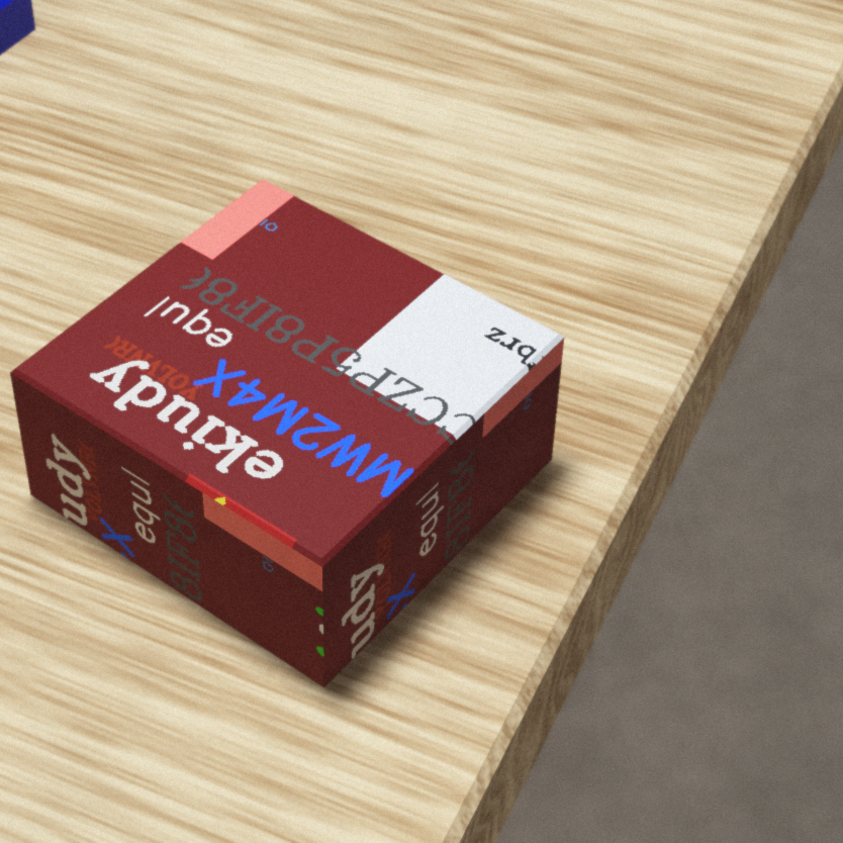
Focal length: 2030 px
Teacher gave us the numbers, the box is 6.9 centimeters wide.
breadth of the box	6.9 centimeters
